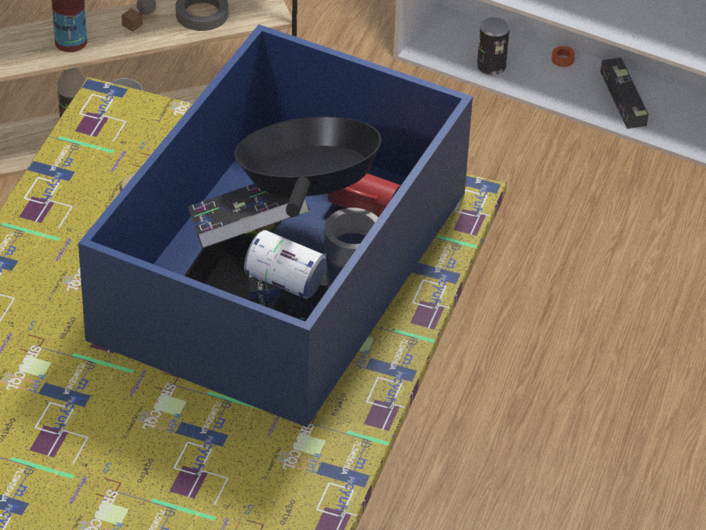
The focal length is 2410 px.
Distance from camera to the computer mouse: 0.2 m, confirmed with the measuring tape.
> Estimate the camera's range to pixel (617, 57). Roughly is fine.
5.5 m
